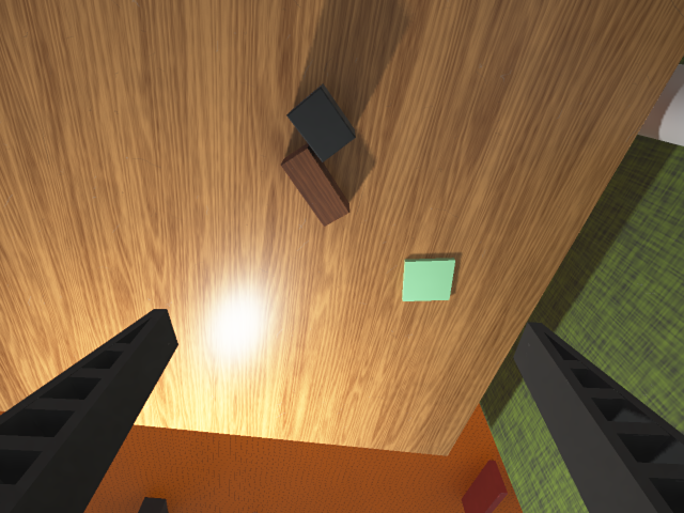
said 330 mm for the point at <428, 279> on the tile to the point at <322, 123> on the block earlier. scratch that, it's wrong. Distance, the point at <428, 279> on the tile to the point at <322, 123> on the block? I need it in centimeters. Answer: About 27.3 cm
